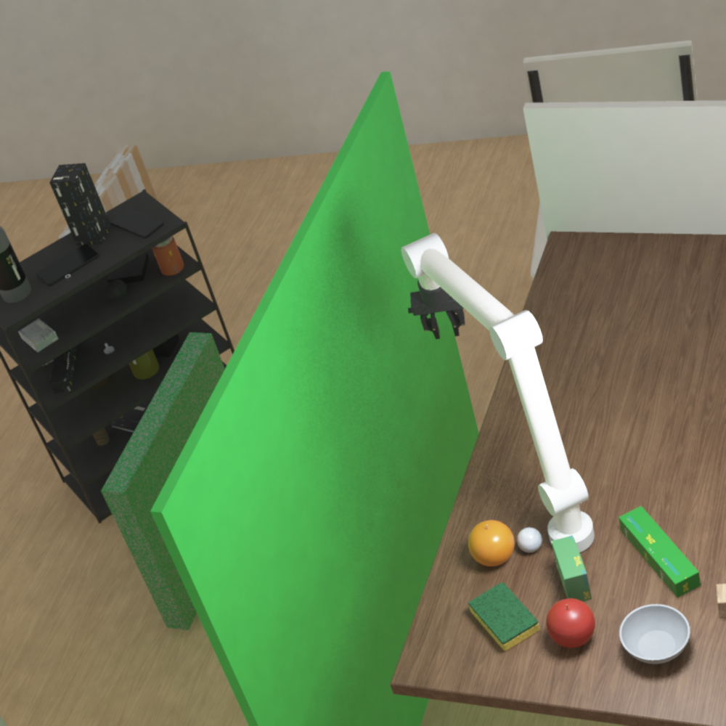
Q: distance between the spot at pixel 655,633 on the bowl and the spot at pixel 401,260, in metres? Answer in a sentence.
The direct distance between the spot at pixel 655,633 on the bowl and the spot at pixel 401,260 works out to 1.11 metres.
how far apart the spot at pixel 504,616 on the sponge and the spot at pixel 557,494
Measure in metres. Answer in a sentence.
As the crow flies, the spot at pixel 504,616 on the sponge to the spot at pixel 557,494 is 0.22 metres.
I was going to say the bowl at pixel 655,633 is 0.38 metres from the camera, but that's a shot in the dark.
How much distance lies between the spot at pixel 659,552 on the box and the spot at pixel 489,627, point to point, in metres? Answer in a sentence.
Going straight from the spot at pixel 659,552 on the box to the spot at pixel 489,627 covers 0.31 metres.
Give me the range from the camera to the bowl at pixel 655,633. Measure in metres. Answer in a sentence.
The depth of the bowl at pixel 655,633 is 2.53 metres.
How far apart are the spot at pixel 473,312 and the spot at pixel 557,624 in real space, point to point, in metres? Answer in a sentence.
The vector from the spot at pixel 473,312 to the spot at pixel 557,624 has a length of 0.52 metres.
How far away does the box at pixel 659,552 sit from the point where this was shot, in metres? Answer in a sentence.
Measured from the camera, the box at pixel 659,552 is 2.61 metres away.
